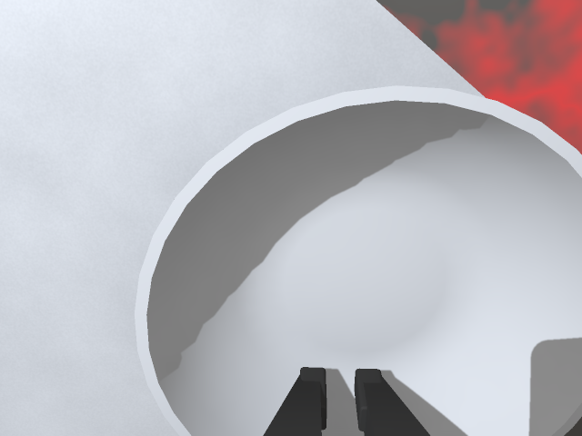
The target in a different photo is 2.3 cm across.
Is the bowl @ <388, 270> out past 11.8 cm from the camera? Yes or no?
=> Yes.
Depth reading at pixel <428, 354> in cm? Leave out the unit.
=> 15
